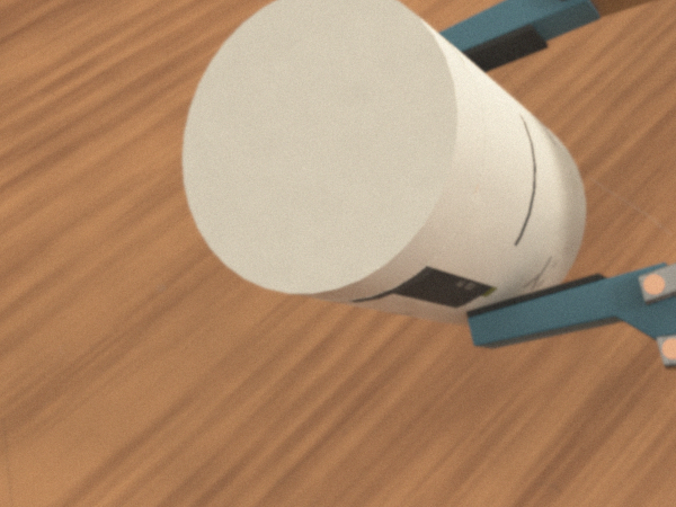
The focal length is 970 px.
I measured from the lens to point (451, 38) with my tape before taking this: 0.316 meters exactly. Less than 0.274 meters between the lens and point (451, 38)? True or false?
false
